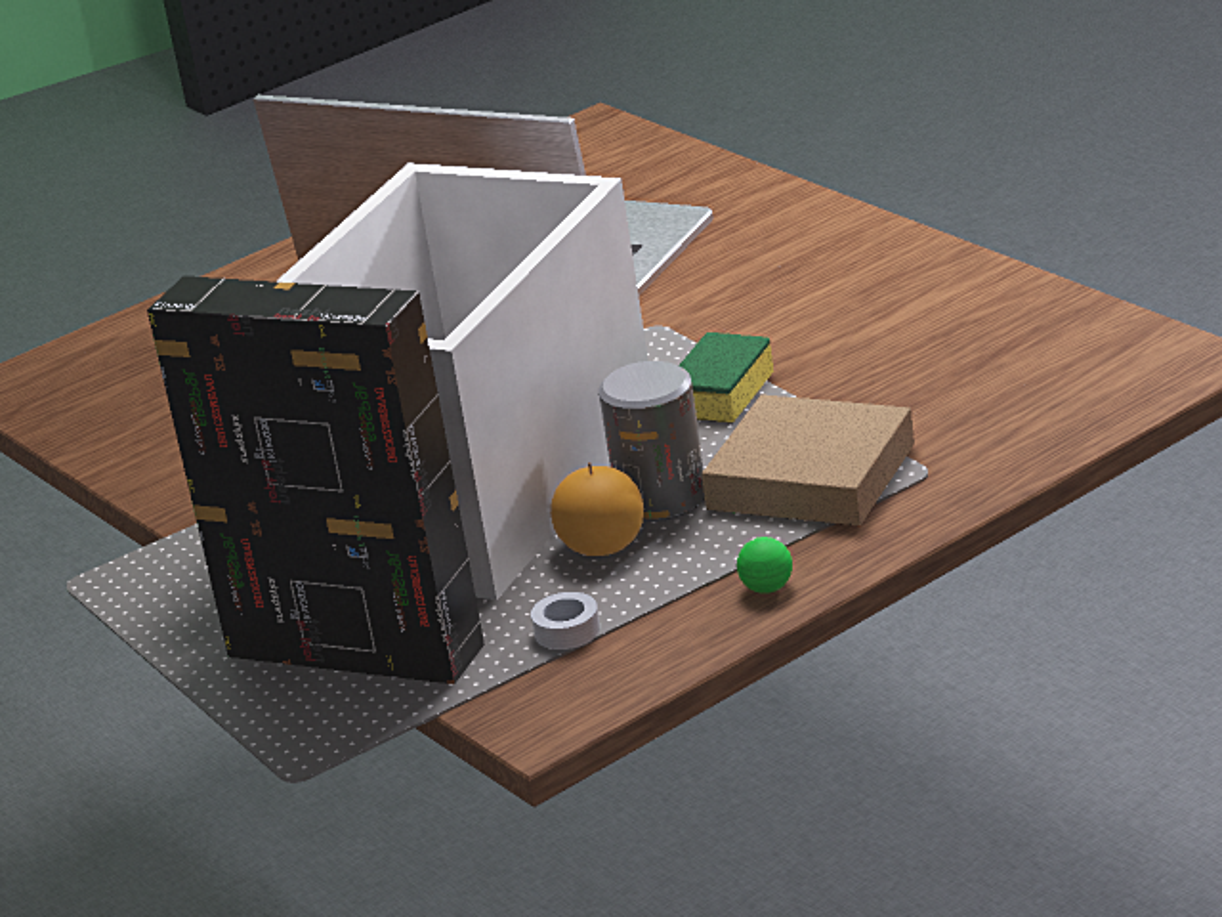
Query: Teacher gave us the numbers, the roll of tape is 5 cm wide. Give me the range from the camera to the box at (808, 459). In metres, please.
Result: About 2.43 metres.
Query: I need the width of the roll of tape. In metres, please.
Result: 0.05 metres.
